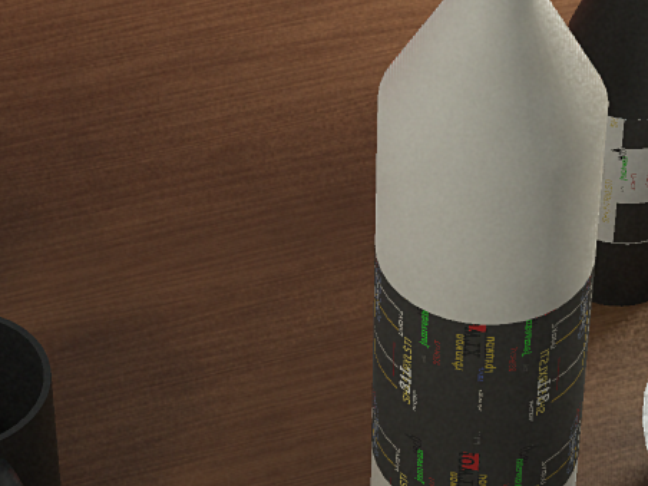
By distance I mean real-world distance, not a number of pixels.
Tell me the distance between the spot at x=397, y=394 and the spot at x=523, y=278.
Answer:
about 0.09 m
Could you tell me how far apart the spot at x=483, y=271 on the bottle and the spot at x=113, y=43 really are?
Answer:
about 0.43 m
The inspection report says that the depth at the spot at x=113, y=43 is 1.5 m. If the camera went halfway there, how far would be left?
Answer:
0.75 m
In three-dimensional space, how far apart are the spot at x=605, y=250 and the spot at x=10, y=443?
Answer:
about 0.28 m
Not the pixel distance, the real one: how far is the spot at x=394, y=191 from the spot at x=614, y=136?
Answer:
about 0.19 m
